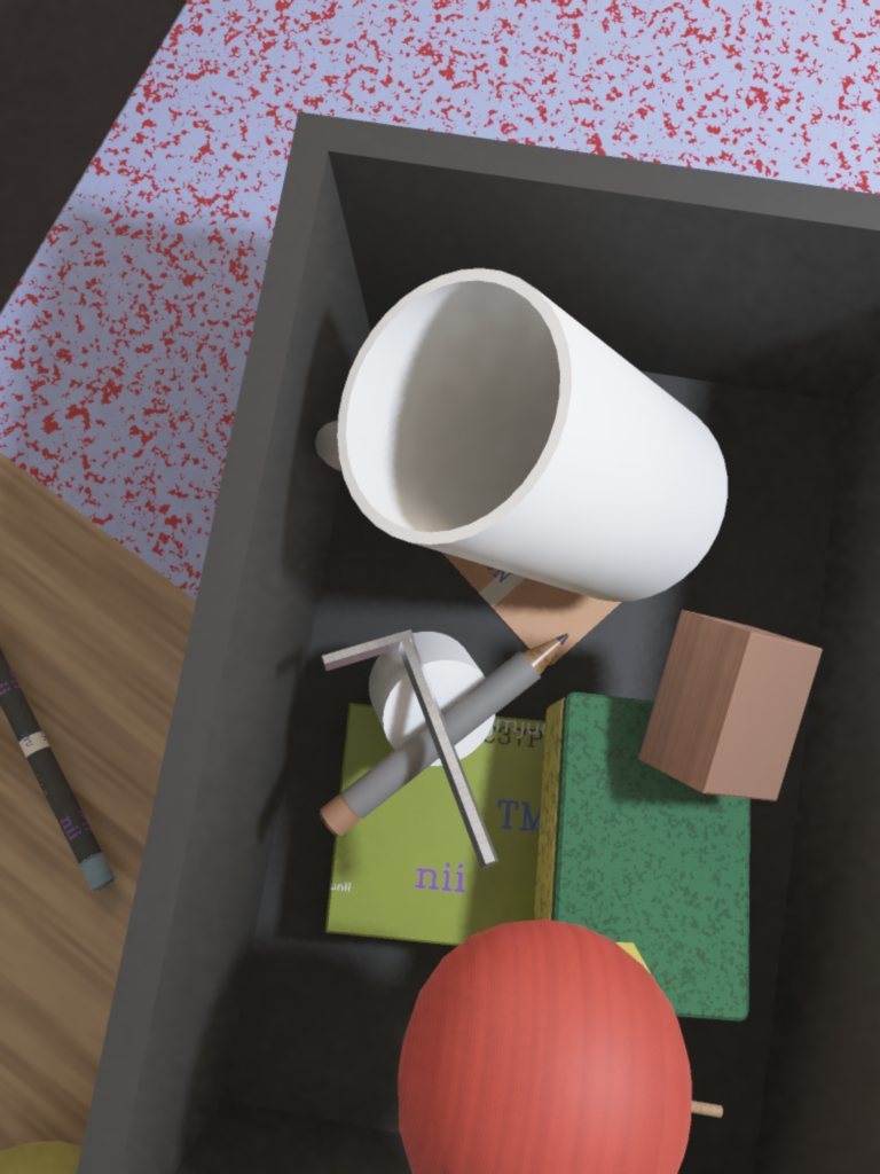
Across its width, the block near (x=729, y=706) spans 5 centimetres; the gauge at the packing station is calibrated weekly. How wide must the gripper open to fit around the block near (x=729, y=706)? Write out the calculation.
True span ≈ 5.0 cm (given)
Answer: 5.0 cm
